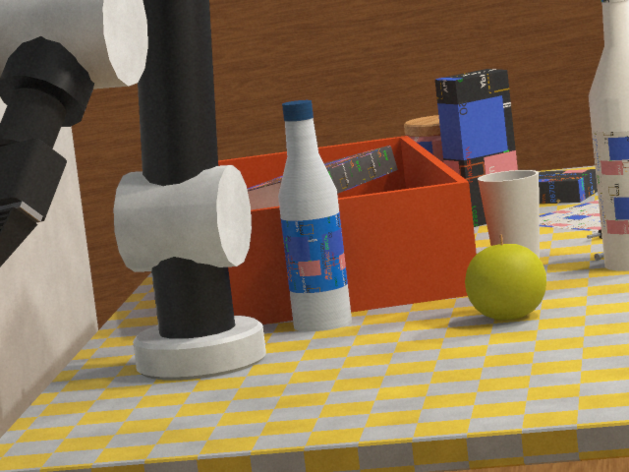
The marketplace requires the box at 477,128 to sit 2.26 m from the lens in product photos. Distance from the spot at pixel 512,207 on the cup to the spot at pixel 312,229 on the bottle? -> 0.25 m.
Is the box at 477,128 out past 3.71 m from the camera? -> No.
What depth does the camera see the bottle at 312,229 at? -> 2.56 m.
